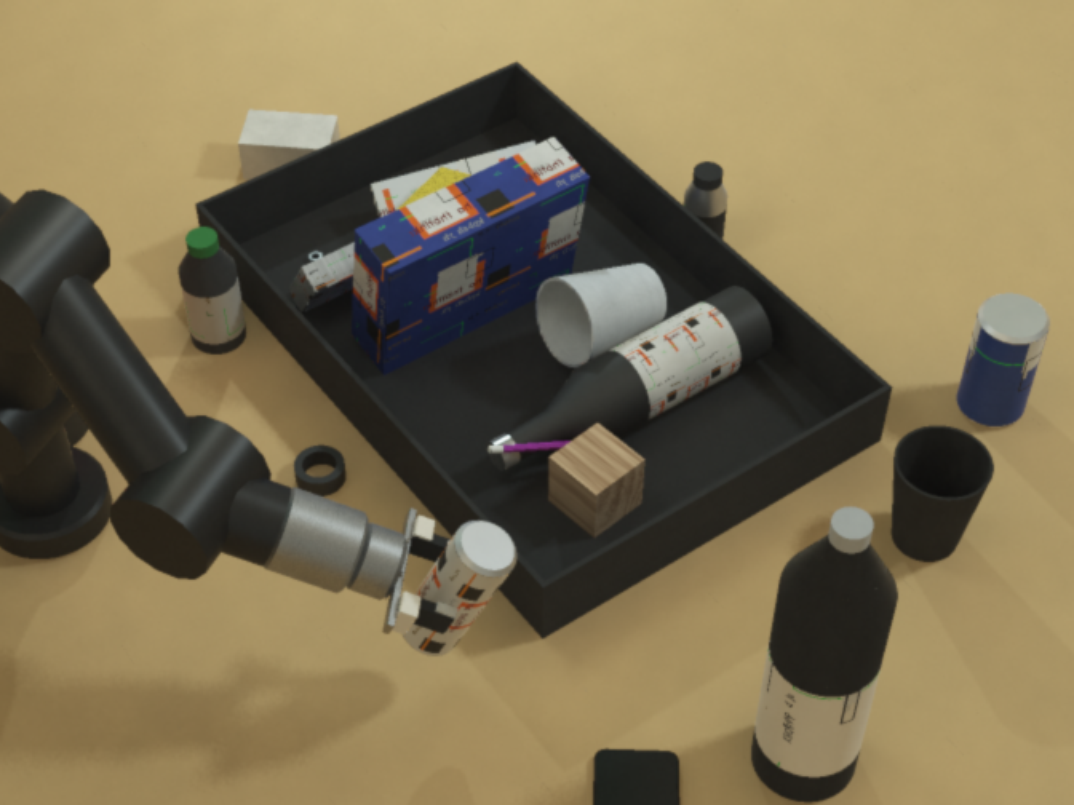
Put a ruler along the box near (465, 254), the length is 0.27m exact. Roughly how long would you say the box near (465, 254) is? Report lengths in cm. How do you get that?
Real size = 27.0 cm (given)
No estimate is needed, so the answer is 27.0 cm.
